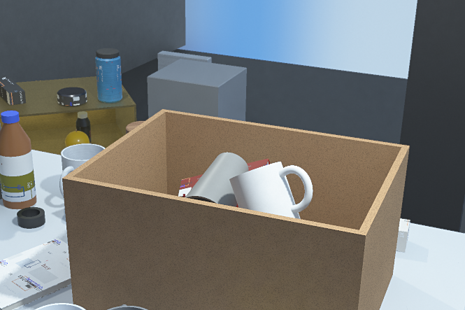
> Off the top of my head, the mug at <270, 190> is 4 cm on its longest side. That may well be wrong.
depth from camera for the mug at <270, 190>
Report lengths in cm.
95.8
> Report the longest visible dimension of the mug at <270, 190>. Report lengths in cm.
10.7
